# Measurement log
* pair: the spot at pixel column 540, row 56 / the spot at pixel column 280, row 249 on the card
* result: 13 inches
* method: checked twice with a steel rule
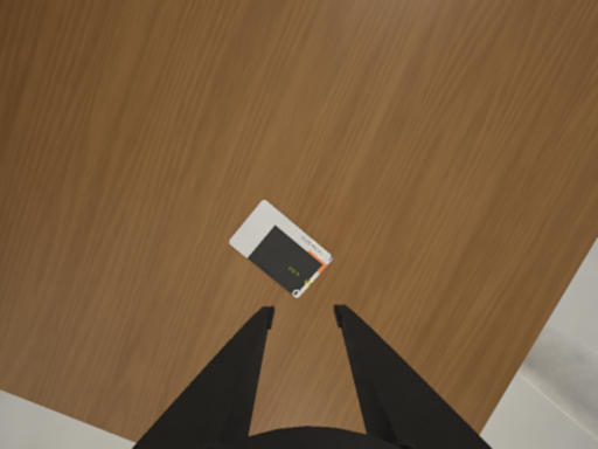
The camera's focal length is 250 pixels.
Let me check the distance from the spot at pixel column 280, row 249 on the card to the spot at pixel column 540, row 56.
13 inches
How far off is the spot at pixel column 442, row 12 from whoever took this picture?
9.7 inches
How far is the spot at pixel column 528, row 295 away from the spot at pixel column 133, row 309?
17.8 inches
